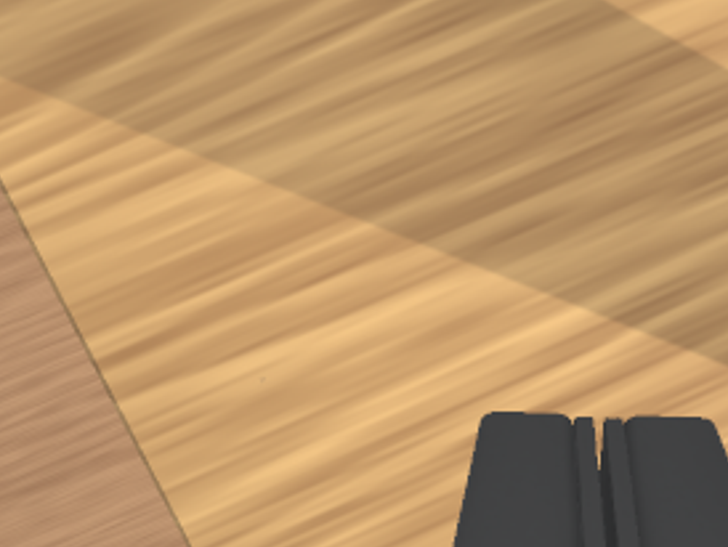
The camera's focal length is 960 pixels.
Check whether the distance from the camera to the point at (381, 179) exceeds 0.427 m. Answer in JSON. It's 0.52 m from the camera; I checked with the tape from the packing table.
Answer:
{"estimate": true}
